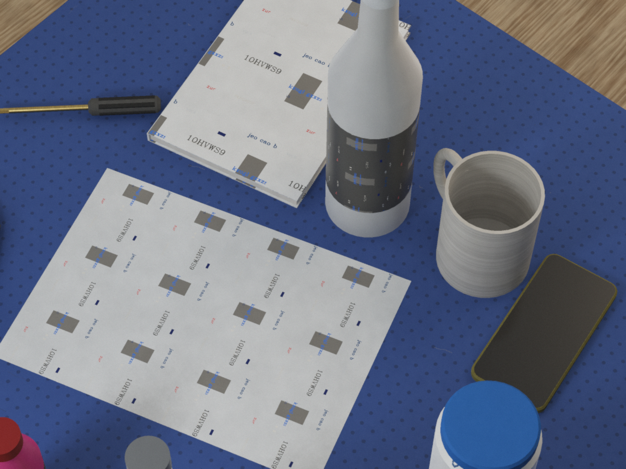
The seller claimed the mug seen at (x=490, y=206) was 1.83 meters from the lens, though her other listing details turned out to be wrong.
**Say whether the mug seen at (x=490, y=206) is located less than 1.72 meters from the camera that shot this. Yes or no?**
Yes

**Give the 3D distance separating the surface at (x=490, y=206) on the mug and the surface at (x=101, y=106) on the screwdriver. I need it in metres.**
Around 0.37 meters

